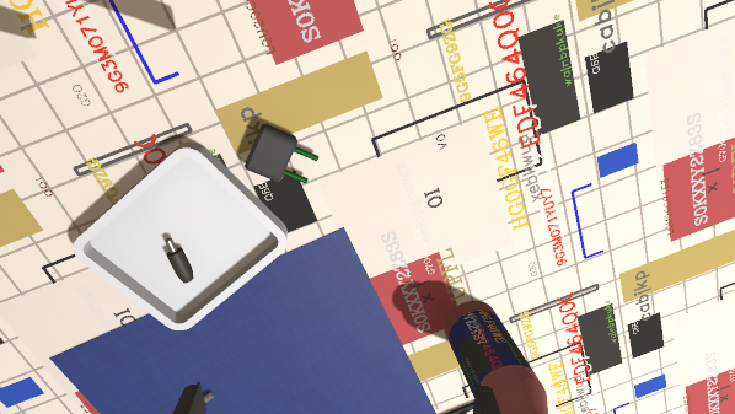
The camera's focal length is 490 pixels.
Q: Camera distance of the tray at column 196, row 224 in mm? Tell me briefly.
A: About 369 mm.
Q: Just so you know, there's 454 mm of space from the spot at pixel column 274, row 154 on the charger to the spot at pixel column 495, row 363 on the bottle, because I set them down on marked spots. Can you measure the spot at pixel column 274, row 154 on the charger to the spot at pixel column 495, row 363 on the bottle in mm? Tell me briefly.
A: 454 mm
